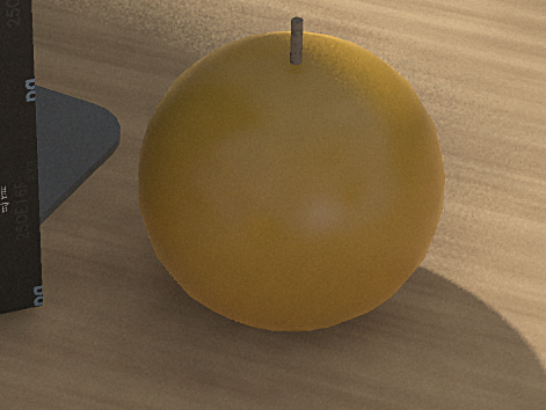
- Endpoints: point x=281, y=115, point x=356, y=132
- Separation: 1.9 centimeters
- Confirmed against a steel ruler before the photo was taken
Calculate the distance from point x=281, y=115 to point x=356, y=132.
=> It comes to 1.9 centimeters.
